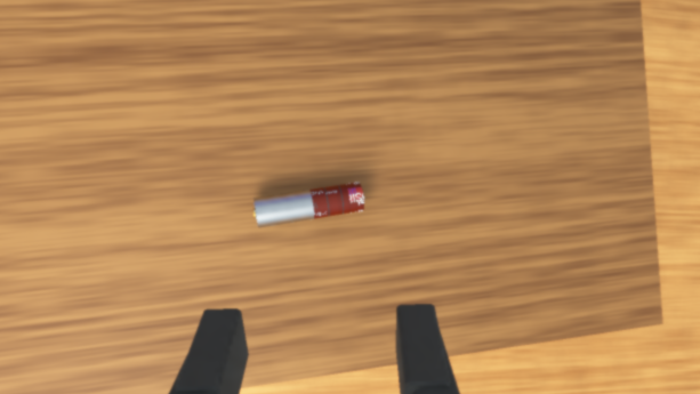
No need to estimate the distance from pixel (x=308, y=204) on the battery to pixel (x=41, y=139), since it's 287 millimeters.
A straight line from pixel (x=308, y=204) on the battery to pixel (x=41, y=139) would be 287 millimeters long.
